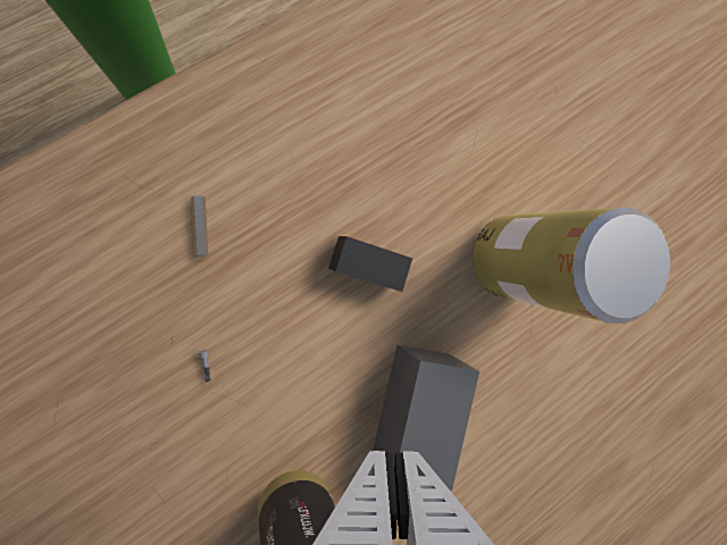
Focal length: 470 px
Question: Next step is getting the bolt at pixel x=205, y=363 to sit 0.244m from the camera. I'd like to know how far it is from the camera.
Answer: Looks like 0.319m.

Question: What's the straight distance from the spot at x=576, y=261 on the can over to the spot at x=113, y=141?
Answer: My estimate is 0.289m.

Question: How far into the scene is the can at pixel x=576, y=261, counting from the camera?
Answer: Its depth is about 0.257m.

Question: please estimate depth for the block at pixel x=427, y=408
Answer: 0.319m, roughly.

